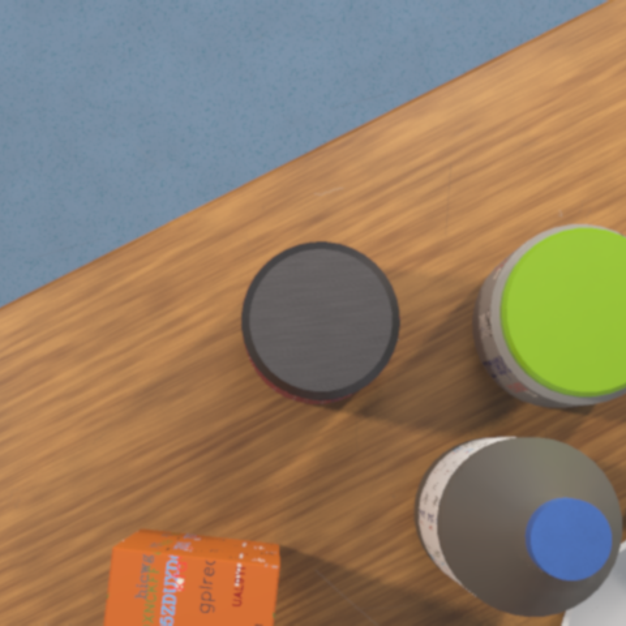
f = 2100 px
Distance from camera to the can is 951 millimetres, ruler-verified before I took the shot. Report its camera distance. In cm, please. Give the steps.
Depth = 95.1 cm, as given
Answer: 95.1 cm
